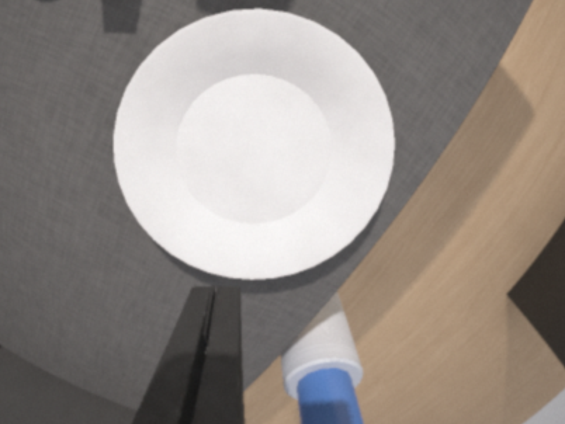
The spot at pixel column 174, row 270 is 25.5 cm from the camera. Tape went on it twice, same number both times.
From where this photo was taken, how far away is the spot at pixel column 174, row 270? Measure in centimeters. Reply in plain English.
The depth is 25.5 cm.
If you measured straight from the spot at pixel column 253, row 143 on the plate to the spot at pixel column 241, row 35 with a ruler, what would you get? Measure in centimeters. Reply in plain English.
It comes to 7.3 cm.
